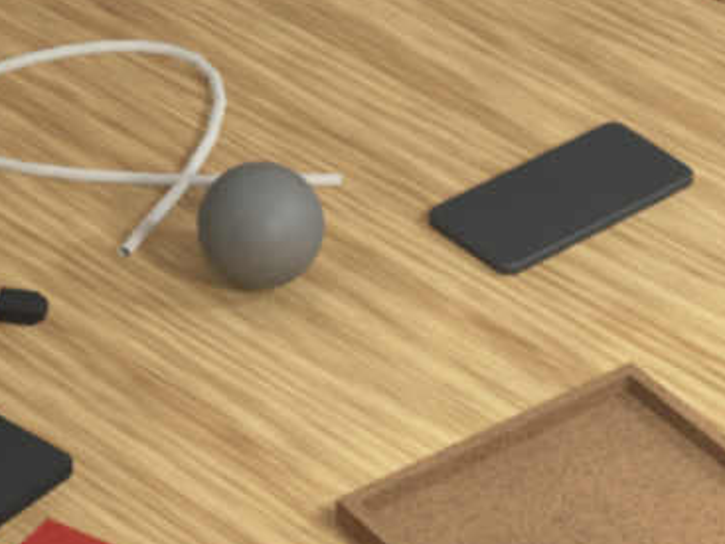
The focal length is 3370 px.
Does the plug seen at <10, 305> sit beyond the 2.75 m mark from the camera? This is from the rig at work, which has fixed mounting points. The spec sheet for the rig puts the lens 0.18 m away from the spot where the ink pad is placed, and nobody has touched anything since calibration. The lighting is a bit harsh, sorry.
no

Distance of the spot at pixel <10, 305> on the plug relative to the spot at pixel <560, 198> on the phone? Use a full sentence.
In the real scene, the spot at pixel <560, 198> on the phone and the spot at pixel <10, 305> on the plug are separated by 0.31 m, point to point.

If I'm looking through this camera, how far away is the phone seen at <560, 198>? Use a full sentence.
In camera coordinates, the phone seen at <560, 198> has a depth of 1.83 m.

